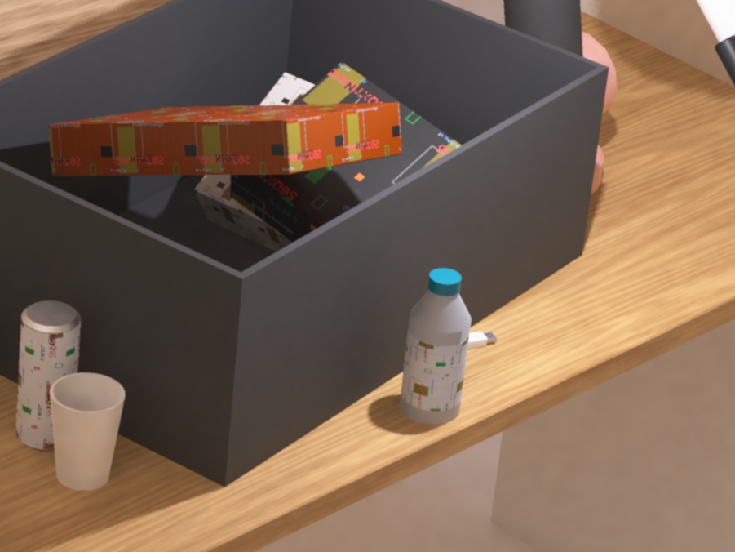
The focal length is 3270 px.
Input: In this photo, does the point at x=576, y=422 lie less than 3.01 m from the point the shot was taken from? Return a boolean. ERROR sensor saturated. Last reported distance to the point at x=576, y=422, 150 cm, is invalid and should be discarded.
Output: false
